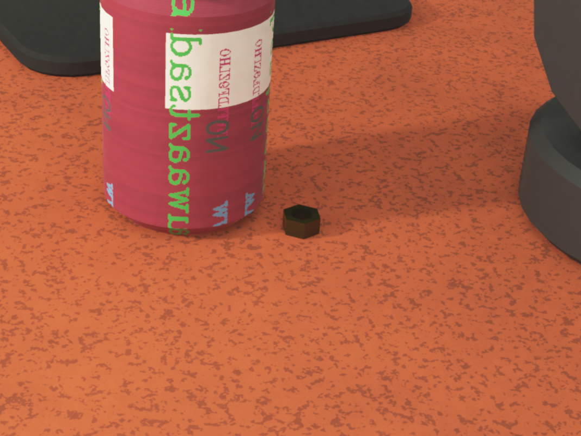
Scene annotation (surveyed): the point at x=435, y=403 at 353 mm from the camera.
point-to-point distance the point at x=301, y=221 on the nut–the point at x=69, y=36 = 193 mm.
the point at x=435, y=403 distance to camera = 353 mm.
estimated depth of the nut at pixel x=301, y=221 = 429 mm.
